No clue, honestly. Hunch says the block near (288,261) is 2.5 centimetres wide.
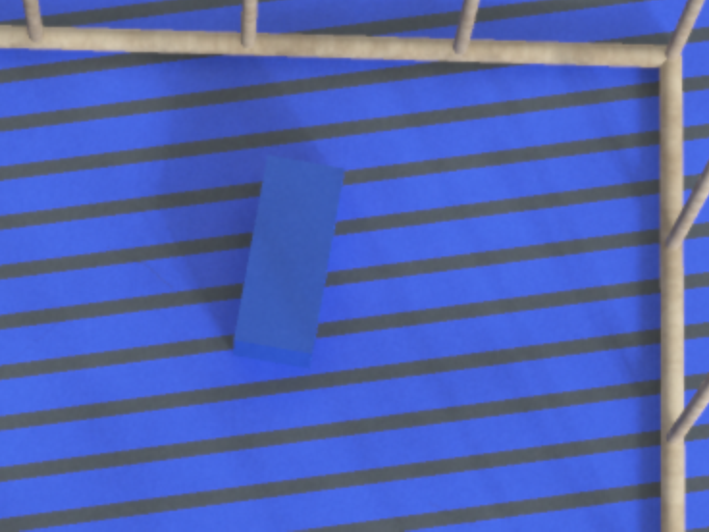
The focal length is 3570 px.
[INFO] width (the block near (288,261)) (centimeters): 1.8
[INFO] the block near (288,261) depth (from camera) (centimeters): 81.4
